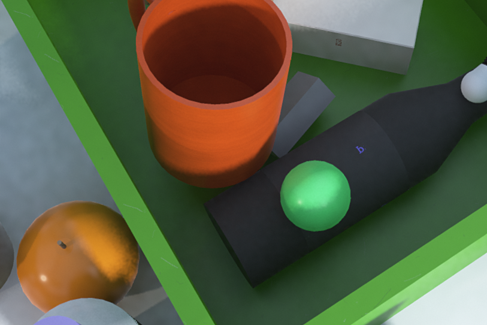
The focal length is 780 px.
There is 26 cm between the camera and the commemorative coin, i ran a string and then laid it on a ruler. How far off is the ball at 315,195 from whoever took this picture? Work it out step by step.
True size ≈ 3.9 cm
Opposite edges: (280, 196), (350, 196)
Apparent size = 350 − 280 = 70 px
Depth = focal length × true size / apparent size = 780 × 3.9 / 70 = 43.5 cm
